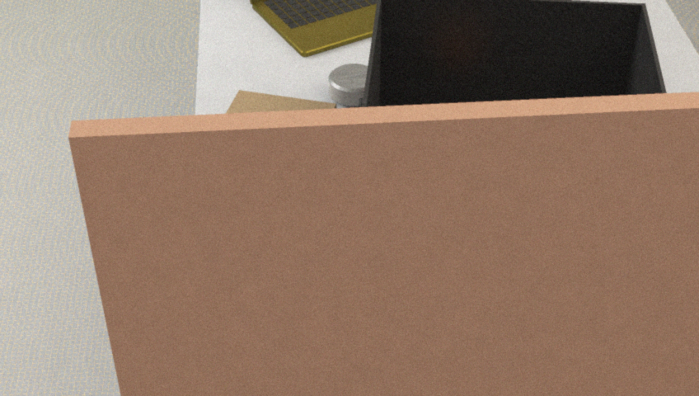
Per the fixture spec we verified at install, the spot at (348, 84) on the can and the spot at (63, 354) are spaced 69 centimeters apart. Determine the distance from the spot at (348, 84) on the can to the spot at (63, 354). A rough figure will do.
69 centimeters.
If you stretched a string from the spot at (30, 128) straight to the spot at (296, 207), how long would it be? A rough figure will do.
Approx. 171 centimeters.
